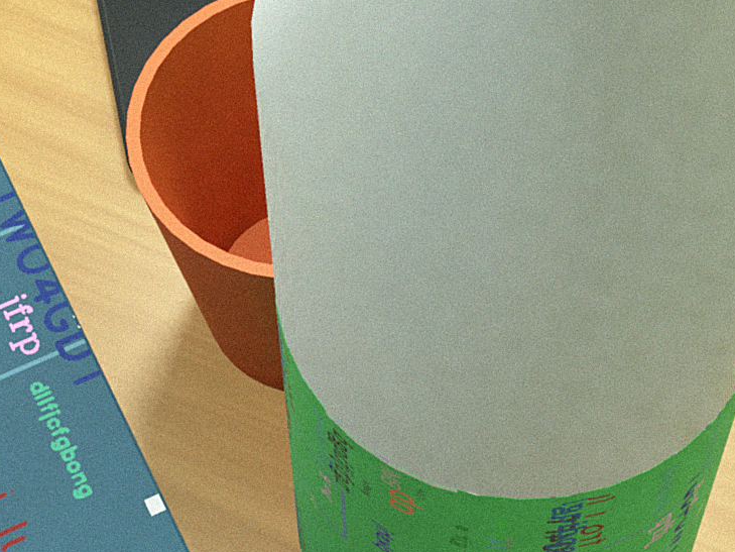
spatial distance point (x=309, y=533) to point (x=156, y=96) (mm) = 111
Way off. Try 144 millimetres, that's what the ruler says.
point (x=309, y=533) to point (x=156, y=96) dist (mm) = 144
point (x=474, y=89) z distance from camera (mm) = 391
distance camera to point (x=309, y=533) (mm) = 609
